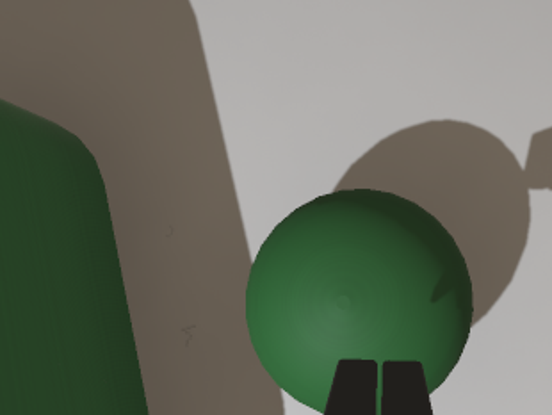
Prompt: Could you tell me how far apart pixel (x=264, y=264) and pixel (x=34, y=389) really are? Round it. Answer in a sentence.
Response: My estimate is 6 cm.

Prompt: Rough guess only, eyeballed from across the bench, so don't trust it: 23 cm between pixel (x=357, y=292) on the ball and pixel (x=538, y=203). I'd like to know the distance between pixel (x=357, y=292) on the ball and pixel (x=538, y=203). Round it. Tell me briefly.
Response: Looks like 8 cm.

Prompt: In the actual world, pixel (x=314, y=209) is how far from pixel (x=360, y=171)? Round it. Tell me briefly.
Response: Approximately 5 cm.

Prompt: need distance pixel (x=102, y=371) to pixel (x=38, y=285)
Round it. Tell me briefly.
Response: Approximately 3 cm.

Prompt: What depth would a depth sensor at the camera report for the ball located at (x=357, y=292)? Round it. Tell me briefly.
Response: Approximately 14 cm.

